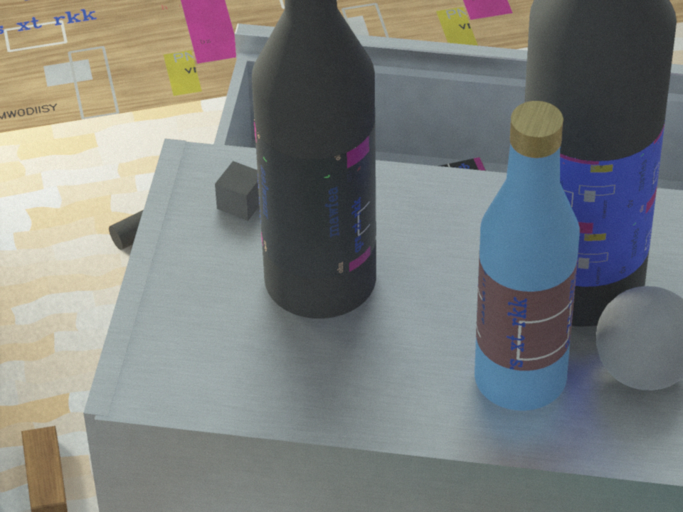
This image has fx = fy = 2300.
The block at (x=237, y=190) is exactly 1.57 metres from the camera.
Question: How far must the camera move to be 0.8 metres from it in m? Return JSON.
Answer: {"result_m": 0.77}

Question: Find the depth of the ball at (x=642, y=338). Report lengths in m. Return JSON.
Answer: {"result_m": 1.43}

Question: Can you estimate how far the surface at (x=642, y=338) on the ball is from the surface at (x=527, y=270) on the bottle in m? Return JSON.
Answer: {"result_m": 0.11}

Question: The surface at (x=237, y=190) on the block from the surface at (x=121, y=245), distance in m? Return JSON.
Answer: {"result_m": 0.53}

